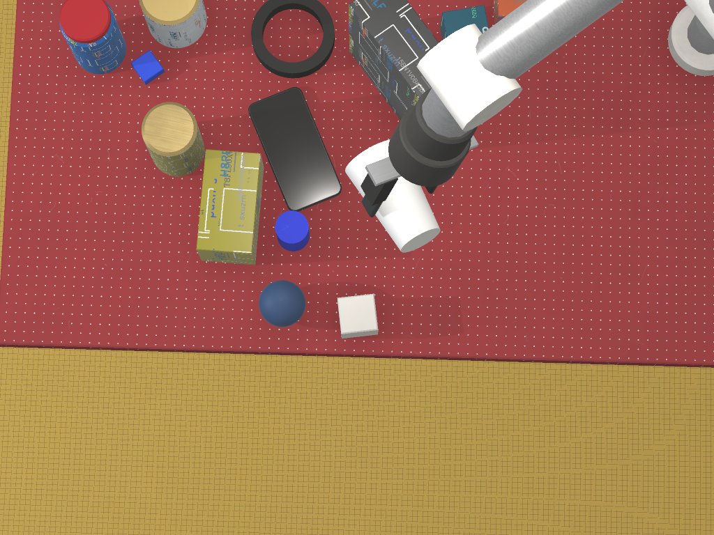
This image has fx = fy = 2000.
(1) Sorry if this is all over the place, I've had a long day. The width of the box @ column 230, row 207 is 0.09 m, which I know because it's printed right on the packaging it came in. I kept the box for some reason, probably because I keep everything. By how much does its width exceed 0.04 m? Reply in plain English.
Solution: That comes to 0.05 m.
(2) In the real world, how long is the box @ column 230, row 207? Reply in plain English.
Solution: Along its longest axis, the box @ column 230, row 207 measures 0.18 m.
